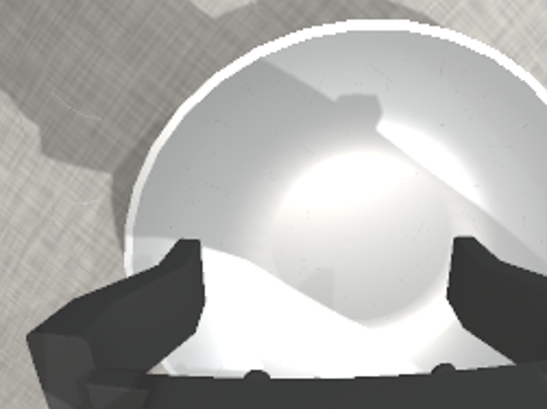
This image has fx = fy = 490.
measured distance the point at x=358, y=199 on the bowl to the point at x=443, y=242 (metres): 0.044
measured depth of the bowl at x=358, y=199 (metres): 0.199
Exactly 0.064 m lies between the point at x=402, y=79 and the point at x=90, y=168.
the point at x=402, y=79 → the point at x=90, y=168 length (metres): 0.064
